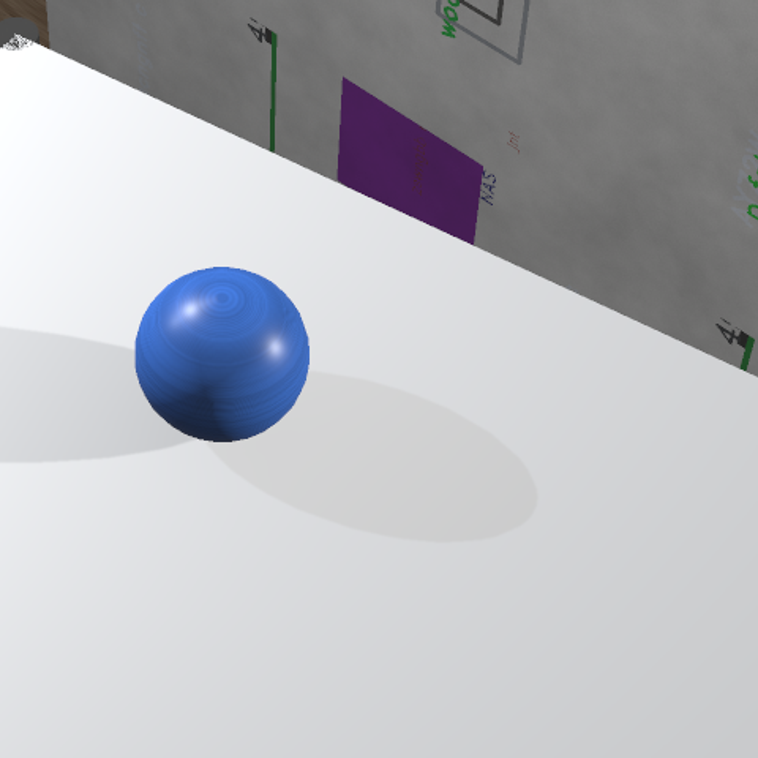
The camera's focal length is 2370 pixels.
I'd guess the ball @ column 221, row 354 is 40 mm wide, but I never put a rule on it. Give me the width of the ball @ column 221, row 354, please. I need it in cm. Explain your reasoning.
Distance ≈ 52.9 cm
Edges: (135, 354), (308, 354)
Size in pixels = 308 - 135 = 173 px
Physical size = distance × size in pixels / focal length = 52.9 × 173 / 2370 = 3.9 cm
